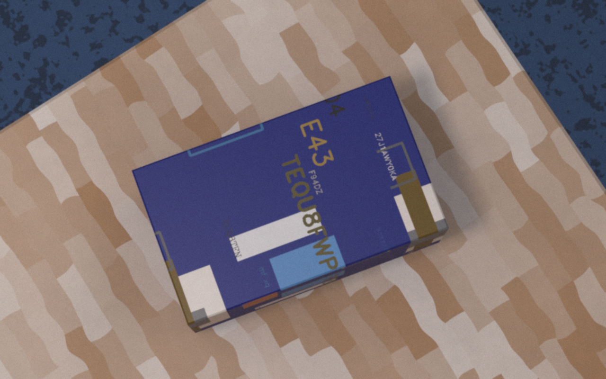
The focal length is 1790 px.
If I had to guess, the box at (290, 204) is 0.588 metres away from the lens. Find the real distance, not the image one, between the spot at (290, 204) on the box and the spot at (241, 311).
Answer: 0.065 metres
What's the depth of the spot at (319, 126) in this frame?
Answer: 0.824 metres
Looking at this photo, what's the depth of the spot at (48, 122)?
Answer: 0.888 metres
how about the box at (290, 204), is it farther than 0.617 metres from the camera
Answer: Yes
